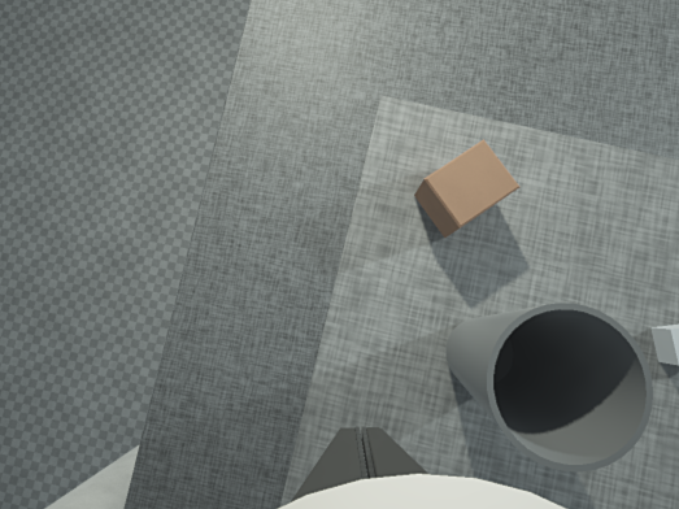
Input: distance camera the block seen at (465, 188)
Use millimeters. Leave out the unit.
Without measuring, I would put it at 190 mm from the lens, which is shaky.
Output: 251
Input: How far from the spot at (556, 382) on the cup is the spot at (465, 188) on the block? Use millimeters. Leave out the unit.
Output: 136
